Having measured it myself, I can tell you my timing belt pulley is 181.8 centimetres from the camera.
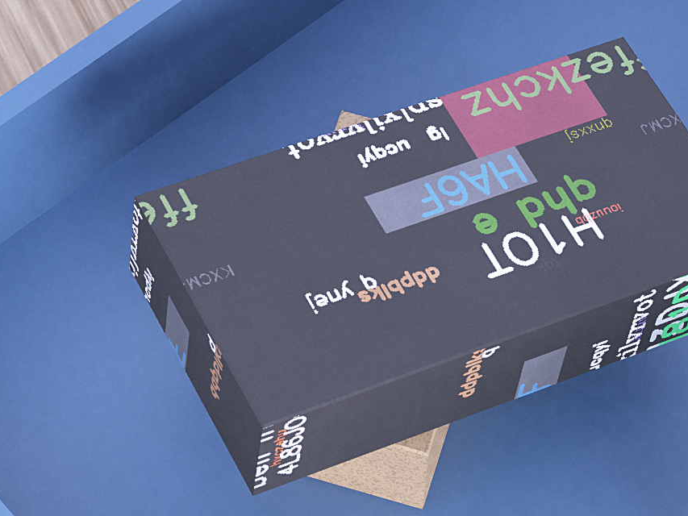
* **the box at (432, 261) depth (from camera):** 89.2 centimetres
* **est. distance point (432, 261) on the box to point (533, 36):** 17.9 centimetres
